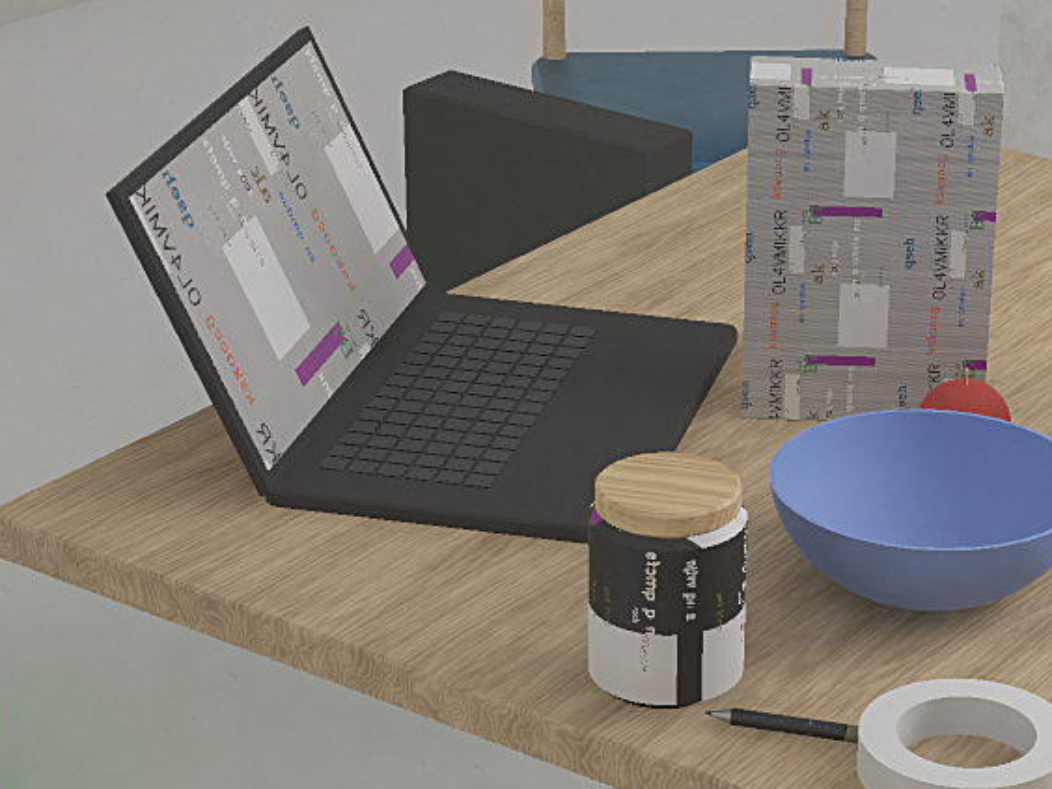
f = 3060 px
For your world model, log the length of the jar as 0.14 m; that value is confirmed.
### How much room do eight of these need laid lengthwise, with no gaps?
1.12 m

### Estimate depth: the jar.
Around 1.65 m

